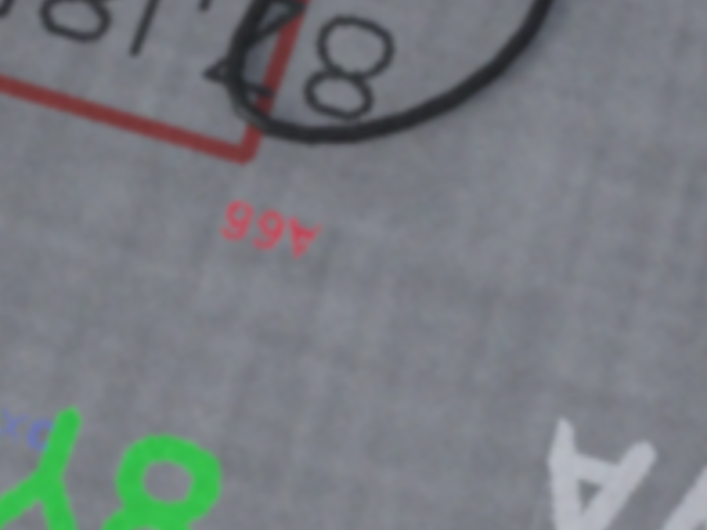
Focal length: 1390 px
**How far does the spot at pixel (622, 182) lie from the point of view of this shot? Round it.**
24 cm

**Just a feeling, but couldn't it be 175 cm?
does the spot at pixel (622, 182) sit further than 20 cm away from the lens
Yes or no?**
yes

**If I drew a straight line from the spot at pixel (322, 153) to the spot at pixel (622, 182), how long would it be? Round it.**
5 cm

